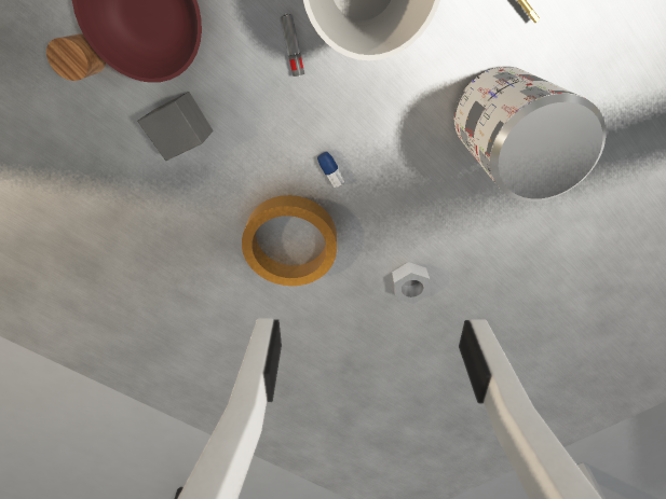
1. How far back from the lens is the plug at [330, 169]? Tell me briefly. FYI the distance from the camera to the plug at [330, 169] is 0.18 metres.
The answer is 0.18 metres.
